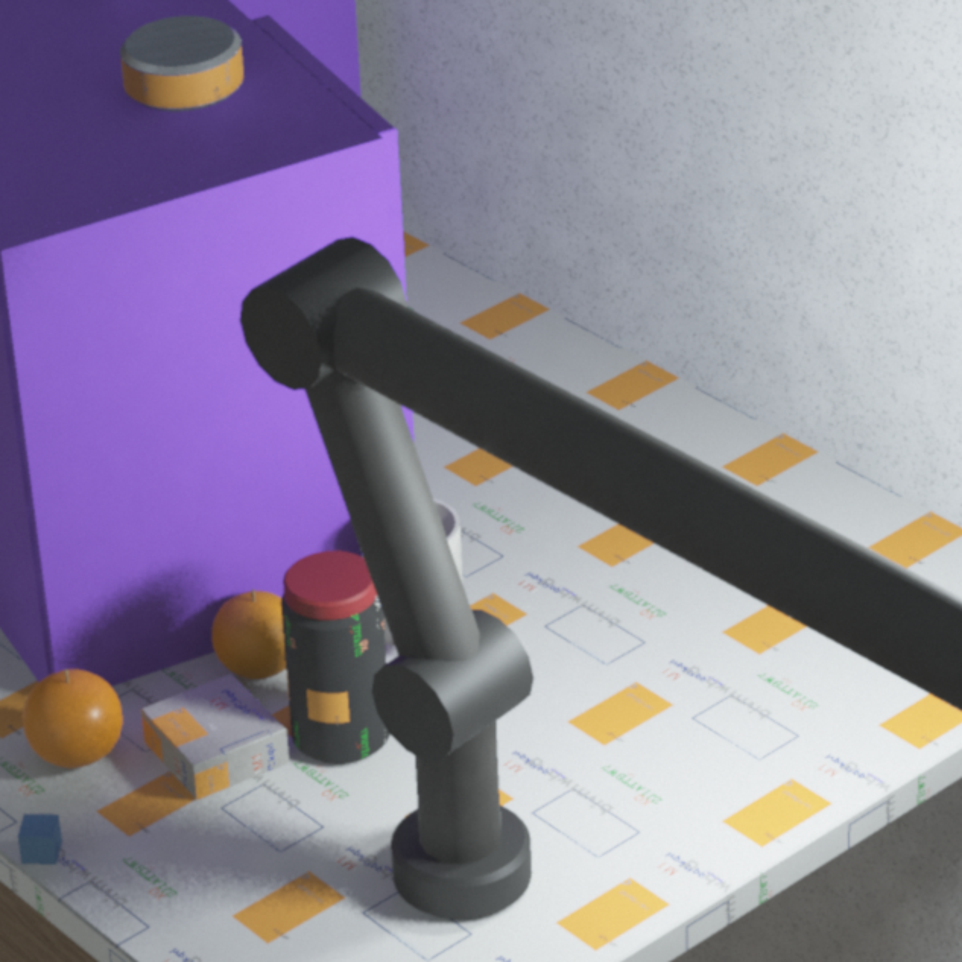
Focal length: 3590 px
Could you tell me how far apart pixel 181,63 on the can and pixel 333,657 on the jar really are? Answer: 0.43 meters.
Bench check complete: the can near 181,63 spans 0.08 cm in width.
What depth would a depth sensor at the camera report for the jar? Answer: 2.43 meters.
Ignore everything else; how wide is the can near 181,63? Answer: About 0.08 meters, going by the photo. Is 0.08 cm a typo?
